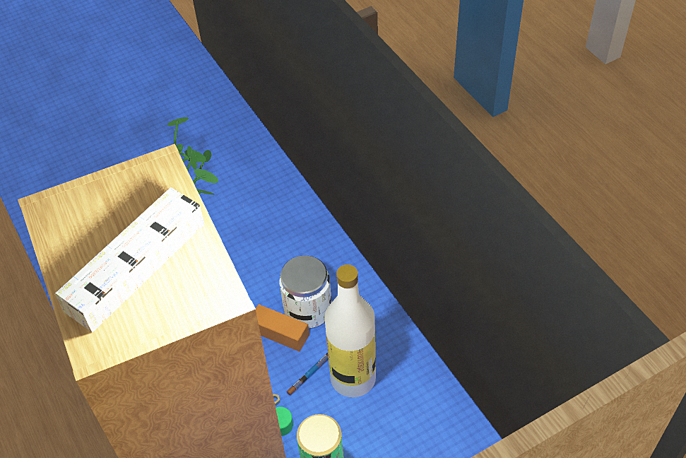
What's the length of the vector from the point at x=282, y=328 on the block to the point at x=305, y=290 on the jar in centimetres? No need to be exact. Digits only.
9
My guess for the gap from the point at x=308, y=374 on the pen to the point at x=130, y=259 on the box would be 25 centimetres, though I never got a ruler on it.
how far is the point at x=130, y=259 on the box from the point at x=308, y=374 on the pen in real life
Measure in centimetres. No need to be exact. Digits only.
56
